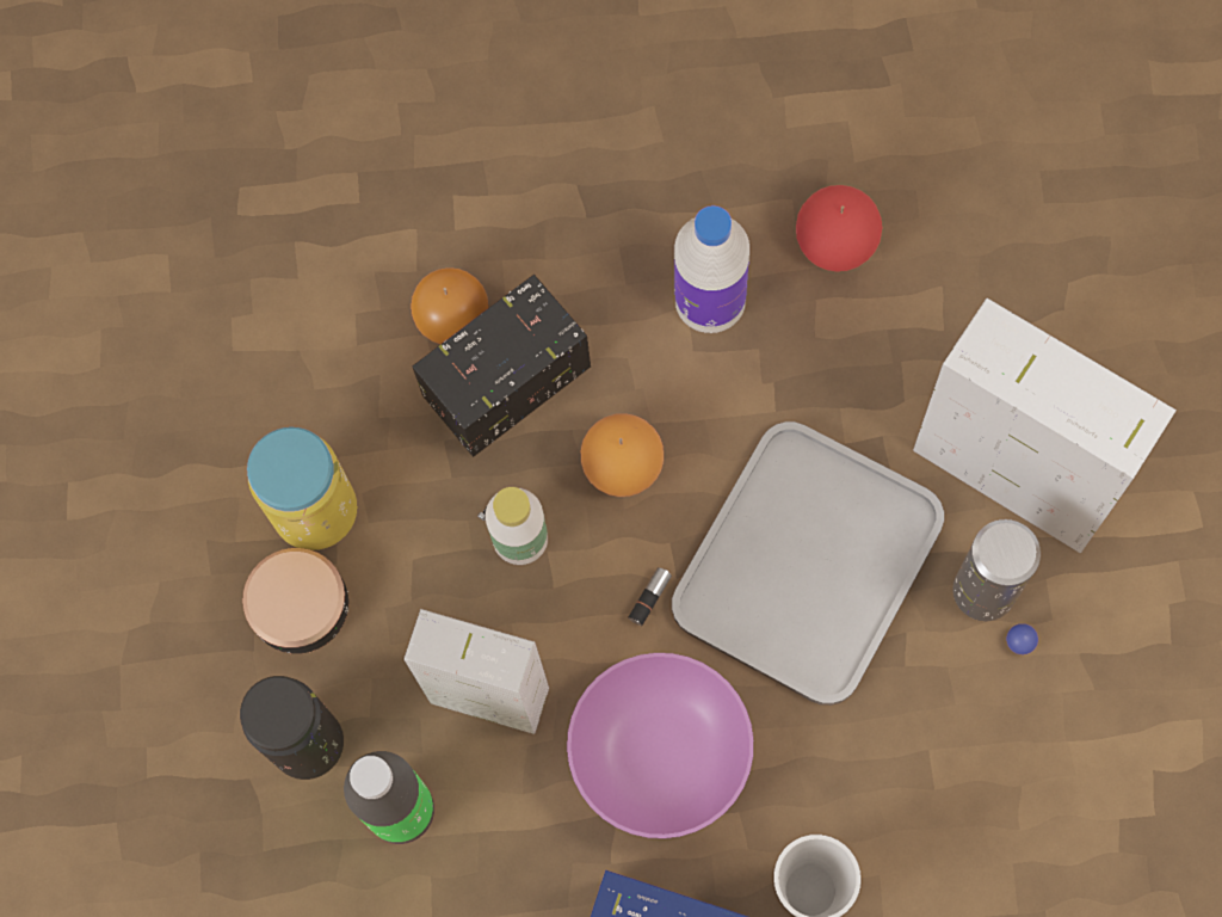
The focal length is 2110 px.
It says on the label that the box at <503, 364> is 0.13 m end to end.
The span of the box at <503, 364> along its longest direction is 0.13 m.
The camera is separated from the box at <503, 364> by 1.66 m.
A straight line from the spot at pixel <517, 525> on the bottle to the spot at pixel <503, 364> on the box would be 0.13 m long.
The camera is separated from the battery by 1.66 m.
